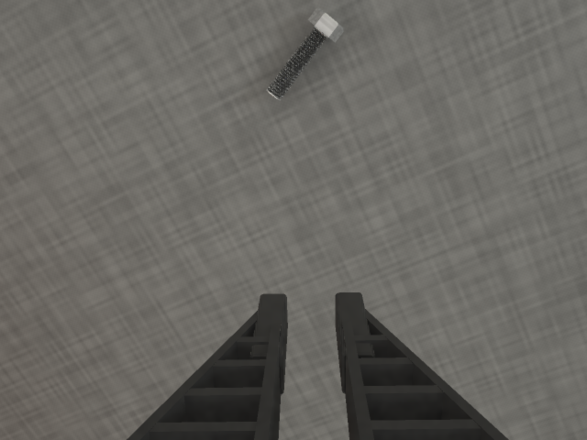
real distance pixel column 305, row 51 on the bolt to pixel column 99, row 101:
0.095 metres
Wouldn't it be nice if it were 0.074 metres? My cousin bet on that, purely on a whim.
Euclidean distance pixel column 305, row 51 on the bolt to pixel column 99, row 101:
0.095 metres
